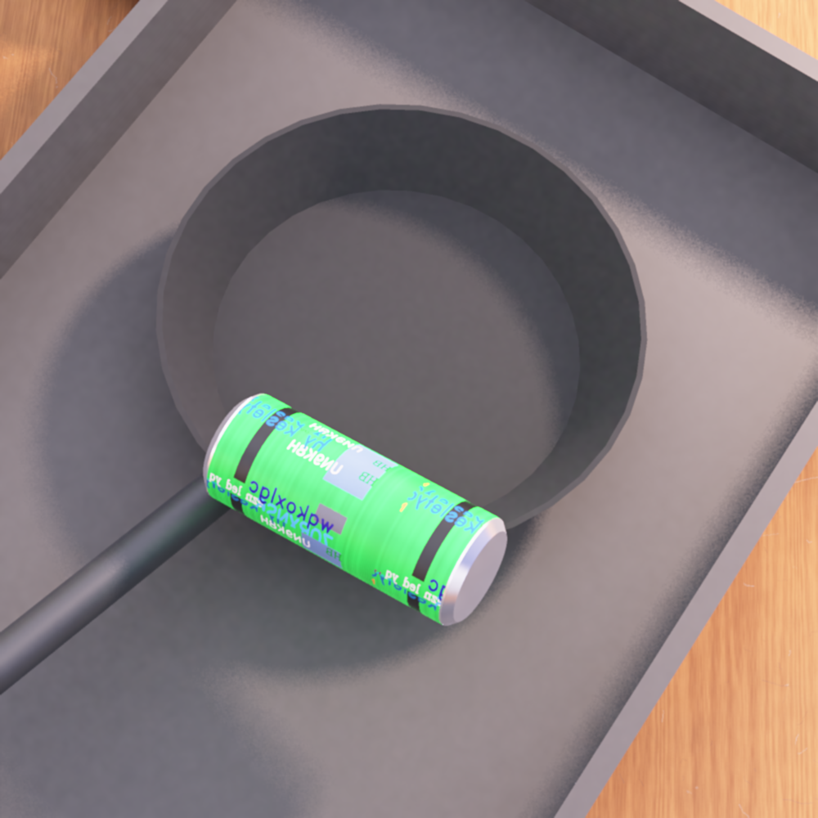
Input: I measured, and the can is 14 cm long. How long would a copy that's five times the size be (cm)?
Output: That comes to 70 cm.
